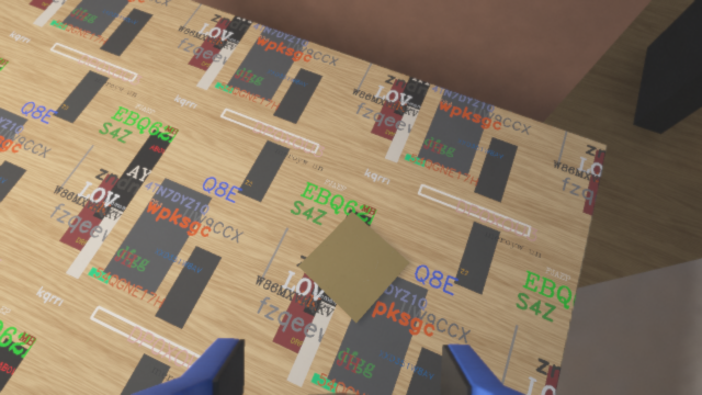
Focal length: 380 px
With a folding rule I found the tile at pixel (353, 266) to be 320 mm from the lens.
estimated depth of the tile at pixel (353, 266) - 320 mm
